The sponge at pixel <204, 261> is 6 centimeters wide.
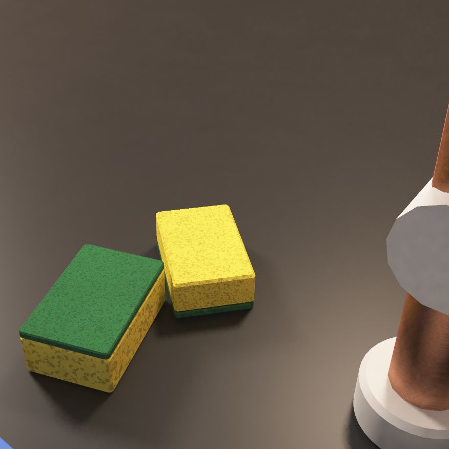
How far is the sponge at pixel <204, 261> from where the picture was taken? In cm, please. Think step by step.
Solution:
True size = 6.0 cm (your figure)
Edges: (164, 265), (247, 254)
Size in the image = √((247 − 164)² + (265 − 254)²) = 84 px
Focal length ≈ 740 px
Distance = focal length × true size / size in the image = 740 × 6.0 / 84 = 52.9 cm
